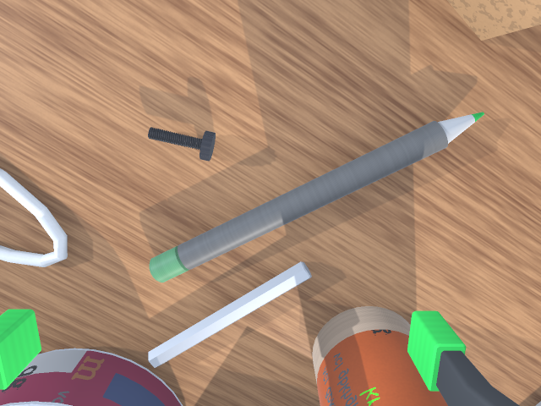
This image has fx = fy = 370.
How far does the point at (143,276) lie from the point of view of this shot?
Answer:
138 millimeters.
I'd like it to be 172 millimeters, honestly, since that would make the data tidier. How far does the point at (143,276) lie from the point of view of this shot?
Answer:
138 millimeters.
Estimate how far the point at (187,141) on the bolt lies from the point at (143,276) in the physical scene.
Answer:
56 millimeters.
